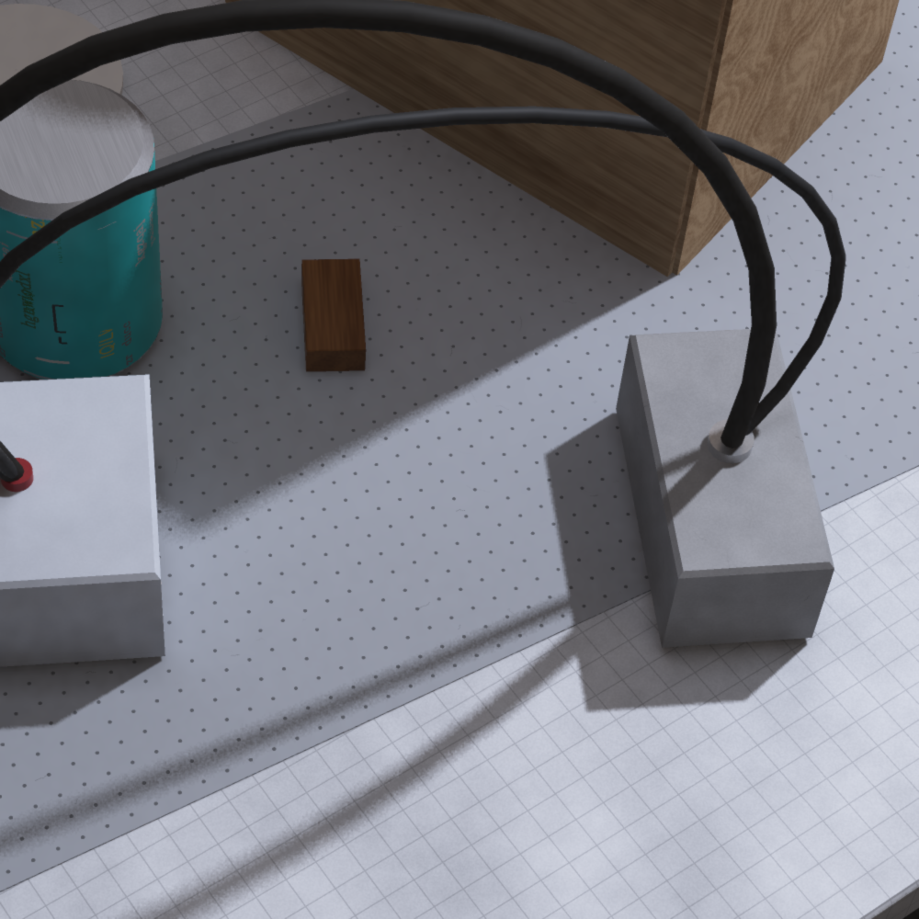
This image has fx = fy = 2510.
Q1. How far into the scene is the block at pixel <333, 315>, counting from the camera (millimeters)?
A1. Close to 1054 millimetres.

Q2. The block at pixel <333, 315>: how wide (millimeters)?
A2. I'd estimate 25 millimetres.

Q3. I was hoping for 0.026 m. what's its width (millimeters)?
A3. 25 millimetres

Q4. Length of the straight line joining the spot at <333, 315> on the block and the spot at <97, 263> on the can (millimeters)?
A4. About 115 millimetres, straight-line.

